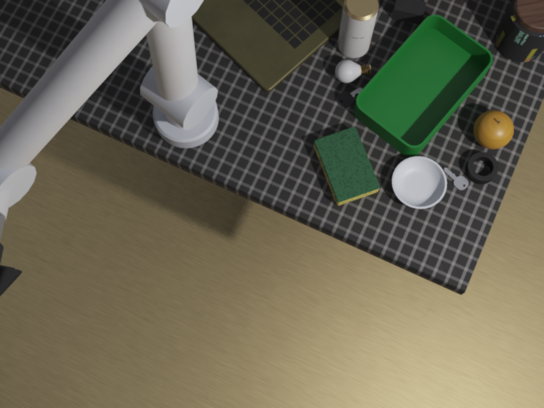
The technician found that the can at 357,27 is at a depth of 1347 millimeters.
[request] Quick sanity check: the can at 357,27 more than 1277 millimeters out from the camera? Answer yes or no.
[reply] yes
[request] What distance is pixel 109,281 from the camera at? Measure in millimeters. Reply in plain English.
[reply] 2324 millimeters from the camera.
